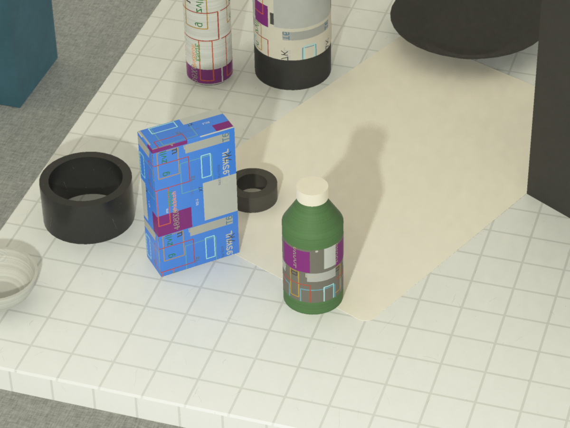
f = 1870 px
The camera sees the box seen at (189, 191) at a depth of 1.81 m.
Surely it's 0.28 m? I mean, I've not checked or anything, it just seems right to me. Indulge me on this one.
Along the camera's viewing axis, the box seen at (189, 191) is 1.81 m out.
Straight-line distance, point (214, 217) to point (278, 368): 0.18 m.
